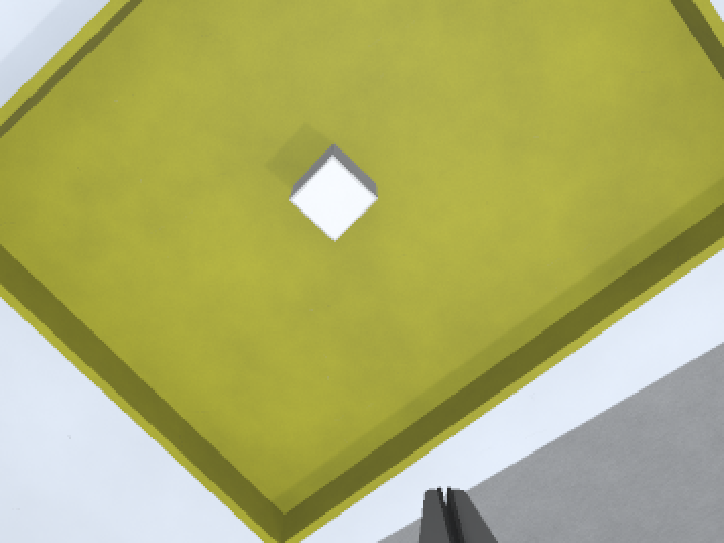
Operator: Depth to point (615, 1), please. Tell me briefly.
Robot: Estimated at 12.3 in.
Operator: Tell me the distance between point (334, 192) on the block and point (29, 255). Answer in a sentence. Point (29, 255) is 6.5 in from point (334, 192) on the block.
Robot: I'll go with the given 6.5 in.
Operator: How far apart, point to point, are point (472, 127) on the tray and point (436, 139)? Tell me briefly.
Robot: Straight line: 0.7 in.
